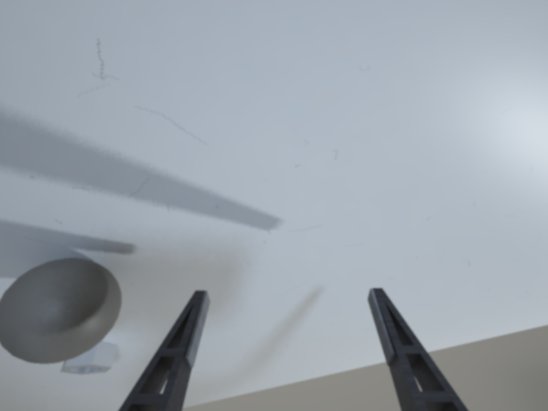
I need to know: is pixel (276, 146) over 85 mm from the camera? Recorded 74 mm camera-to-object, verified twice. no
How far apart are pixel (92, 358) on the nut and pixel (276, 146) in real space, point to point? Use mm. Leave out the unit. 185
